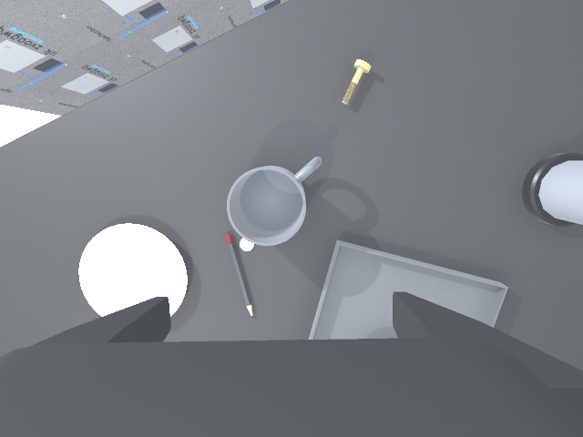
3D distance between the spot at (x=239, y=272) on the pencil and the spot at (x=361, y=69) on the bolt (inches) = 11.6
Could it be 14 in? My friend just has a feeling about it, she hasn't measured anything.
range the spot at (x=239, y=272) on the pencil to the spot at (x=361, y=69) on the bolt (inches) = 11.6
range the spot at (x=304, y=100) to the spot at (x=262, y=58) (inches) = 2.8
